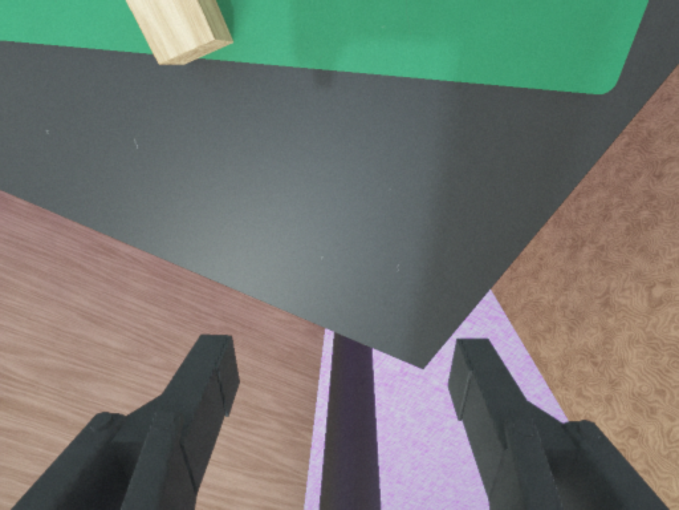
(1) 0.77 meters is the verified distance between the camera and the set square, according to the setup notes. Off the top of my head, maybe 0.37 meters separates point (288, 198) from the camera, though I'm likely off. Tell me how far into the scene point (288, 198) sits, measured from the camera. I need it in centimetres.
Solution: 29.4
